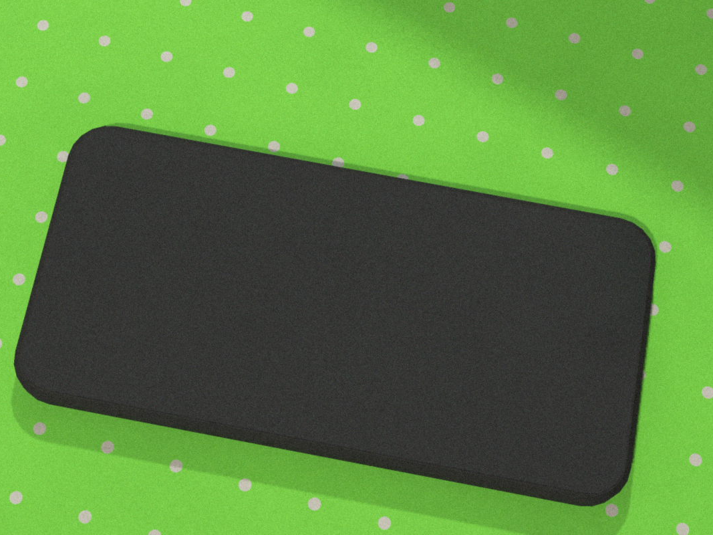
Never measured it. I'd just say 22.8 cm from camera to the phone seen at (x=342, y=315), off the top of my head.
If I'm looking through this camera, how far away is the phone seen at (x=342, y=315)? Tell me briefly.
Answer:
About 31.3 cm from the camera.
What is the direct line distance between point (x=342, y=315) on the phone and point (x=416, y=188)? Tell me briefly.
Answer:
3.6 cm or so.
